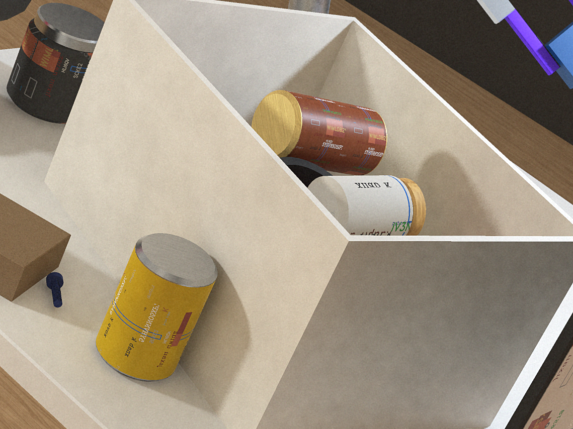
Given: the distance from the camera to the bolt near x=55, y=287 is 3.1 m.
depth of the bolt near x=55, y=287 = 3.1 m
